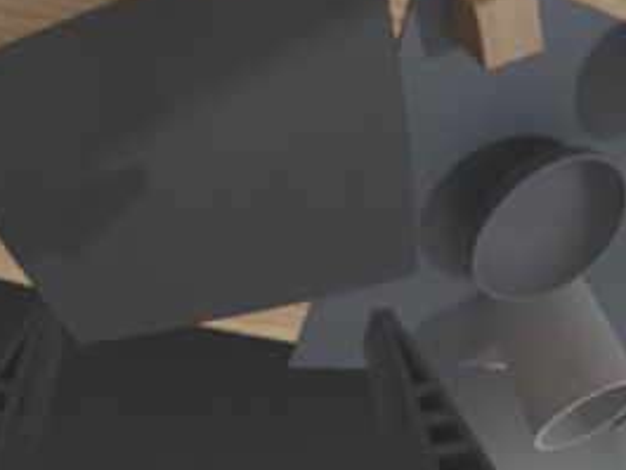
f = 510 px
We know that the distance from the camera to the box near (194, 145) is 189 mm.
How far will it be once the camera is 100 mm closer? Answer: That would be 89 mm.
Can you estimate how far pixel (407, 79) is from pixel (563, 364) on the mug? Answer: 184 mm
